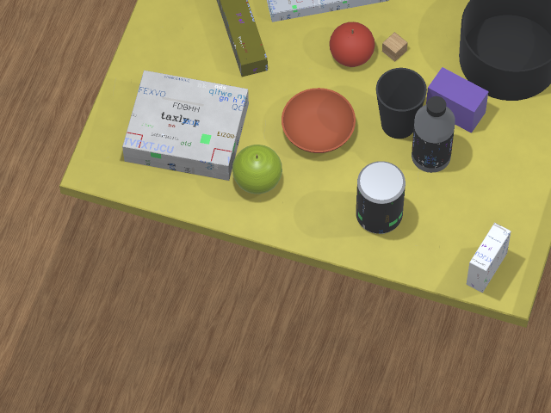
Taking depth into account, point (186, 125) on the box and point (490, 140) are 0.49 meters apart.
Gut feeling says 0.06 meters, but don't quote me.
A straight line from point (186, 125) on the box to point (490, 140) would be 0.49 meters long.
